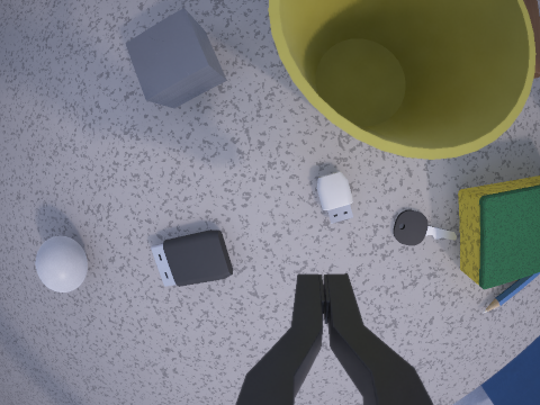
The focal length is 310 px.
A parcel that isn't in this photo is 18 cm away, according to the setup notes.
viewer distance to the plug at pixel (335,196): 18 cm
